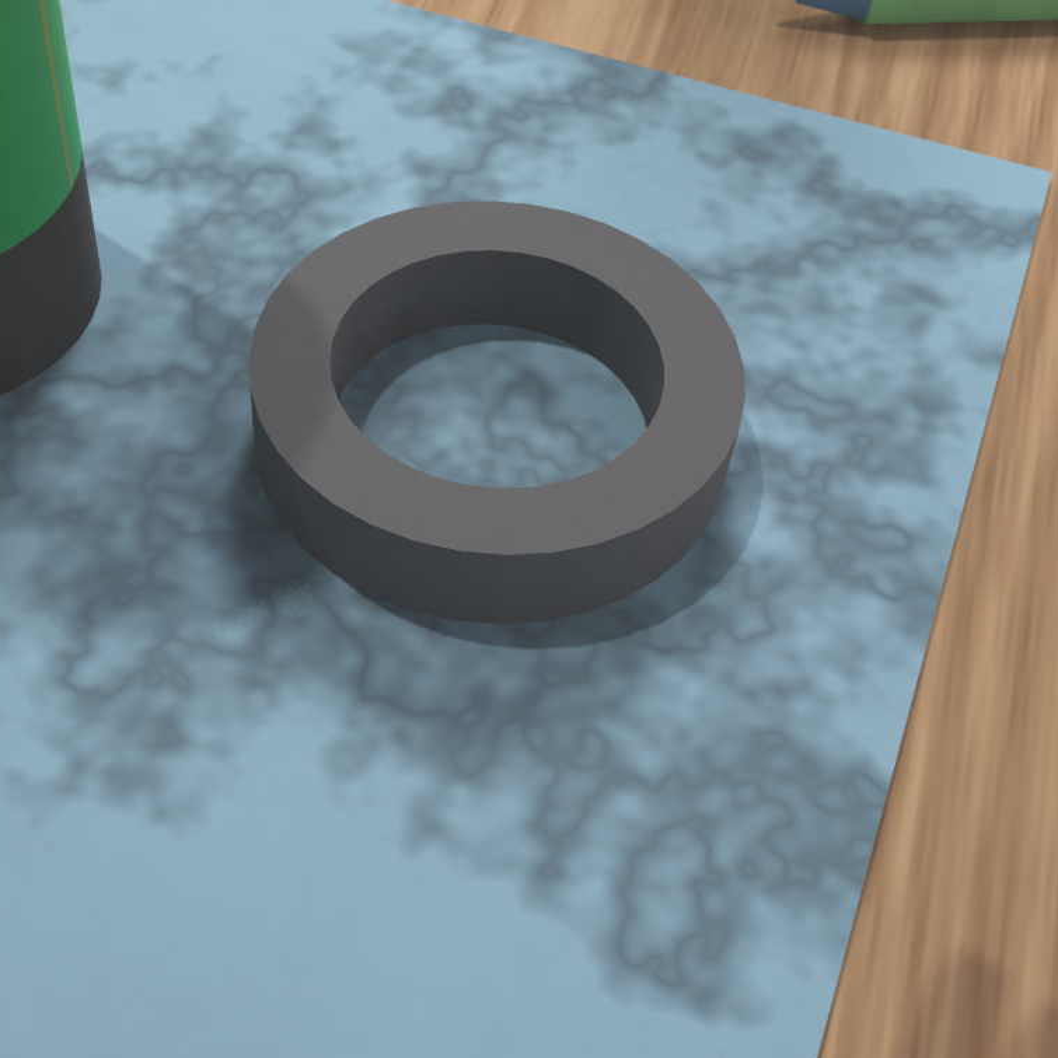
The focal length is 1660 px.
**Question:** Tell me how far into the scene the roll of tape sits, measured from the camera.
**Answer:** 0.346 meters.

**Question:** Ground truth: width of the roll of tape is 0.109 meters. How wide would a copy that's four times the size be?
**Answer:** 0.436 meters.

